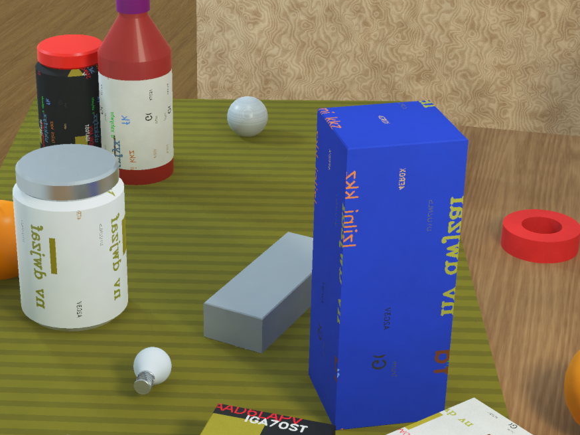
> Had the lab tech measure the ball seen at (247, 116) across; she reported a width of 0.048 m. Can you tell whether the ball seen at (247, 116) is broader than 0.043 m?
yes
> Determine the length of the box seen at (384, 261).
0.26 m
